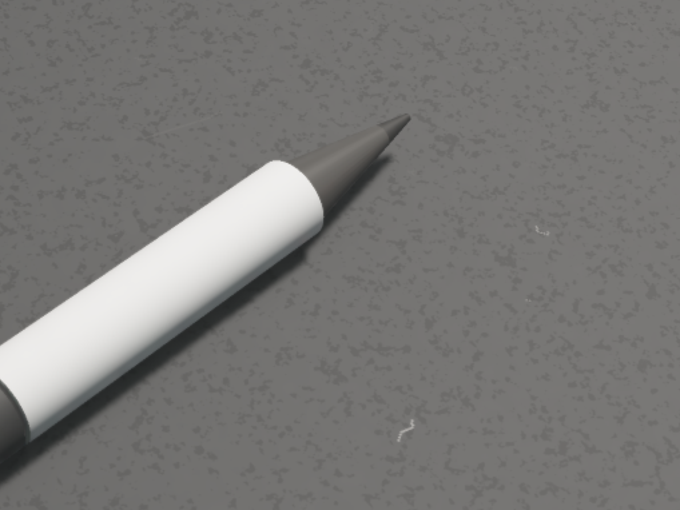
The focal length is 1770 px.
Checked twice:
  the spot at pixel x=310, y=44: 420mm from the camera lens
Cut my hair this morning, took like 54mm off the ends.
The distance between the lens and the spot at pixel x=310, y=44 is 420mm.
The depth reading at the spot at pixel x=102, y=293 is 338mm.
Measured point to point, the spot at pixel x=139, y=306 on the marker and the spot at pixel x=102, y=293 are 8mm apart.
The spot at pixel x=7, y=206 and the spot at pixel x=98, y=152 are 25mm apart.
